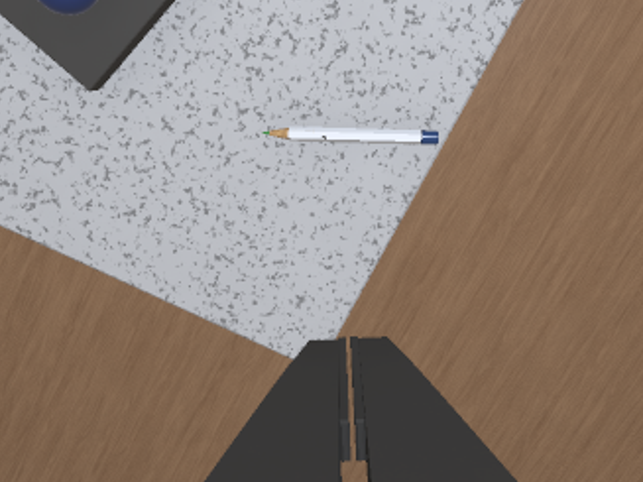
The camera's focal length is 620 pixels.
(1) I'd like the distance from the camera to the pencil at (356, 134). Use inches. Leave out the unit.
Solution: 16.6
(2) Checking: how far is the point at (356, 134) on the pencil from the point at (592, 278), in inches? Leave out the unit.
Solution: 46.4
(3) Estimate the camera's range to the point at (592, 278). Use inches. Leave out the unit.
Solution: 56
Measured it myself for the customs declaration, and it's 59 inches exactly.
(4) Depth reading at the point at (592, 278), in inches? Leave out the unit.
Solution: 59
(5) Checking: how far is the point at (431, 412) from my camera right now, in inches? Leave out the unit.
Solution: 4.2
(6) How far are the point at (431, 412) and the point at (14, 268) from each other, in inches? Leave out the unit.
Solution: 62.7
